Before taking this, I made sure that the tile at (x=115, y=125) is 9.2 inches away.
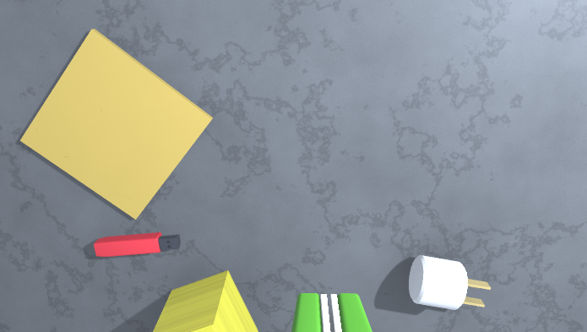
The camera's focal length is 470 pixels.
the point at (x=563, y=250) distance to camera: 10.1 inches
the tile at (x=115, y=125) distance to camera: 9.2 inches
